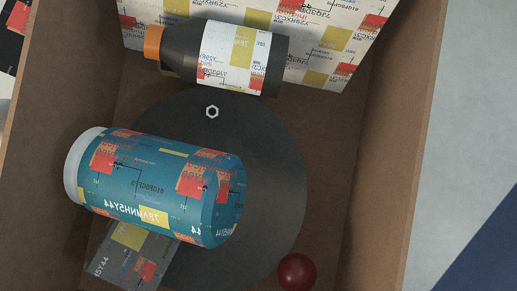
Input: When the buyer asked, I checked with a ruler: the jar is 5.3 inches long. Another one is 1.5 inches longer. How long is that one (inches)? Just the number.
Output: 6.8
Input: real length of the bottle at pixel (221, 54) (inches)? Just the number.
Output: 4.1
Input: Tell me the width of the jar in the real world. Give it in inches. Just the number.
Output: 2.6
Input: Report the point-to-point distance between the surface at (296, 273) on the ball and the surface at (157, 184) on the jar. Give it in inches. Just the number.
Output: 5.6
